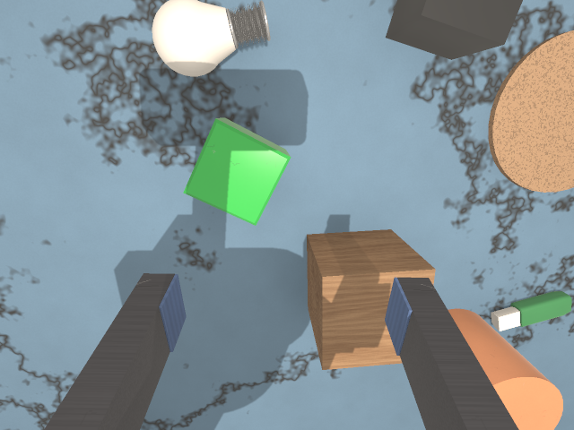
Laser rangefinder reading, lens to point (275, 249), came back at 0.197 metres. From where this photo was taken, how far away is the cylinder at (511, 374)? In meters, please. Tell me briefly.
Depth: 0.165 metres.
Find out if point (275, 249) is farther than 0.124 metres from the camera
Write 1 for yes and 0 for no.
1
